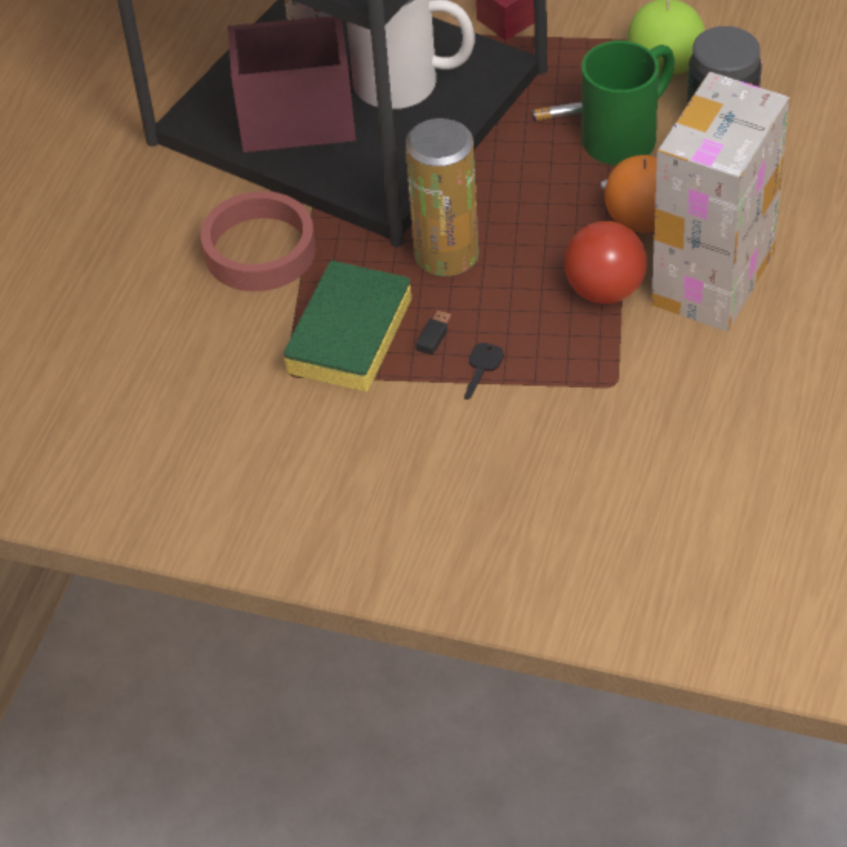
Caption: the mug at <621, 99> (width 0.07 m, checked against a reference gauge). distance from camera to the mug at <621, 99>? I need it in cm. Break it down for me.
Actual span = 7.0 cm (as stated)
Edges: (581, 99), (657, 107)
Apparent span = √((657 − 581)² + (107 − 99)²) = 76 px
Focal length ≈ 2250 px
Depth = focal length × actual span ÷ apparent span = 2250 × 7.0 ÷ 76 = 207.2 cm
